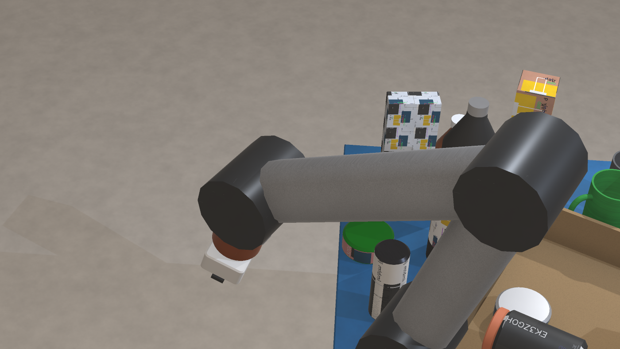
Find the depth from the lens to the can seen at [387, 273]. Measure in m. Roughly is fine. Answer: 1.5 m
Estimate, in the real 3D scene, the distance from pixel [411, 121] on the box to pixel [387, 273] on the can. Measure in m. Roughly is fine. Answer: 0.4 m
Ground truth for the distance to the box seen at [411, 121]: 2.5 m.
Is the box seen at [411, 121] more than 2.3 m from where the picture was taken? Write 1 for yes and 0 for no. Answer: 1
